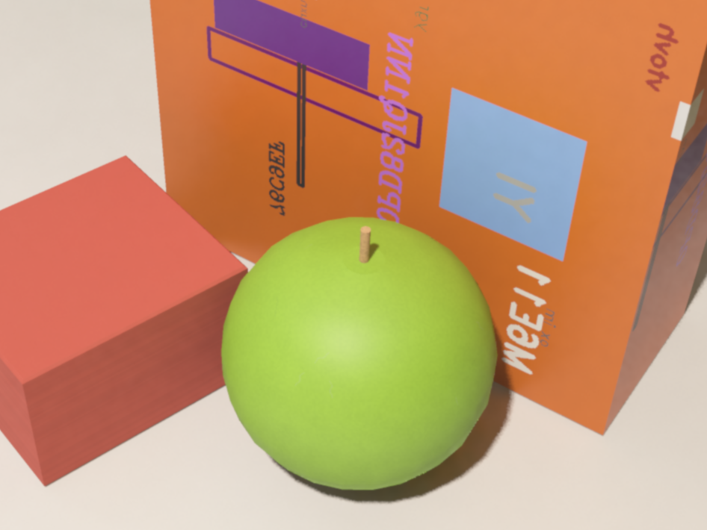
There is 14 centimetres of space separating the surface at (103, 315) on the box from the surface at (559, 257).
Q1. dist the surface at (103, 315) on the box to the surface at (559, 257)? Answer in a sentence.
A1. Between the surface at (103, 315) on the box and the surface at (559, 257), the distance is 14 centimetres.

